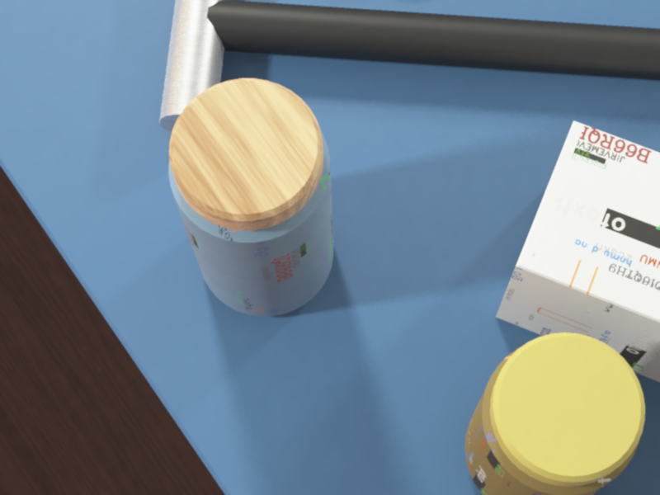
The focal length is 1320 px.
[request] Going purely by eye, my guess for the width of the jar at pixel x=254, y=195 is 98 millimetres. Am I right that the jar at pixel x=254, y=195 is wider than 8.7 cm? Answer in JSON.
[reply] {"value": false}
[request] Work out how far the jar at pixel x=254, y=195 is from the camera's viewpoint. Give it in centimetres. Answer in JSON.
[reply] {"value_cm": 49.4}
